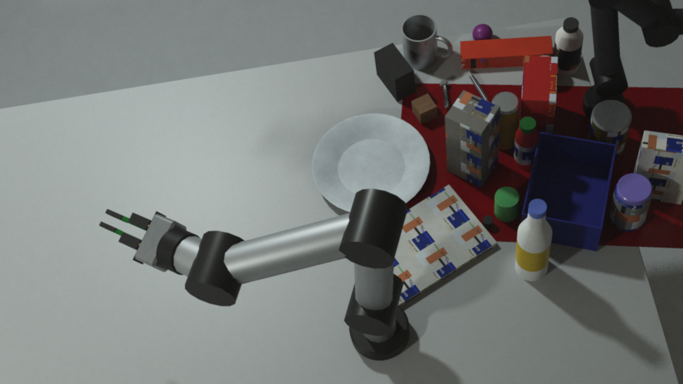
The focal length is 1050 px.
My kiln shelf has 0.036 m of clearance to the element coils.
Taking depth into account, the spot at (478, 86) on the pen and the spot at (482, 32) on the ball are 0.12 m apart.
